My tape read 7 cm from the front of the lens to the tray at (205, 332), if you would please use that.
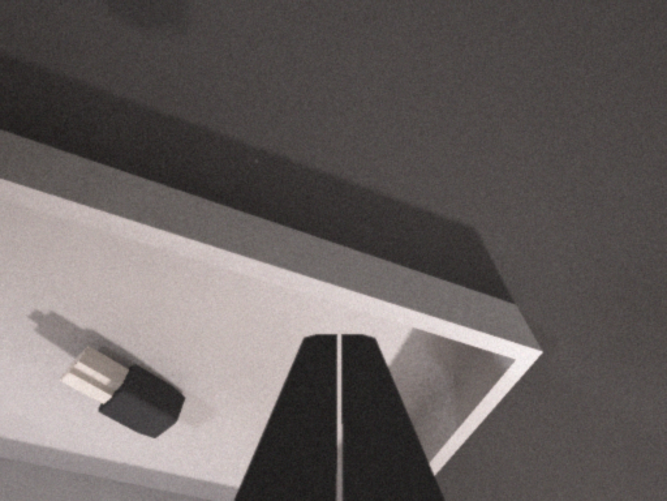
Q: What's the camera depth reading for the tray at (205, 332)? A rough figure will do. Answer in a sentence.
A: The tray at (205, 332) sits 7 cm from the camera.
